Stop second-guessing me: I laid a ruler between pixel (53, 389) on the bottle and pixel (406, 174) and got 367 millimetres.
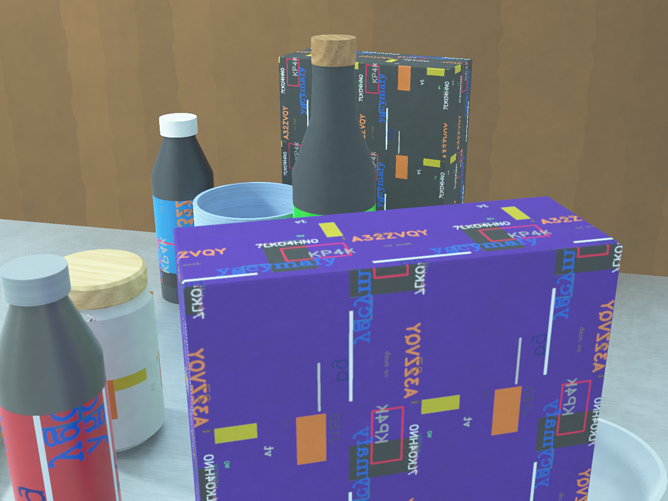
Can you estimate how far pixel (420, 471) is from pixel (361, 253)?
Approximately 92 millimetres.
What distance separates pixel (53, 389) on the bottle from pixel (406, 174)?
367 millimetres.
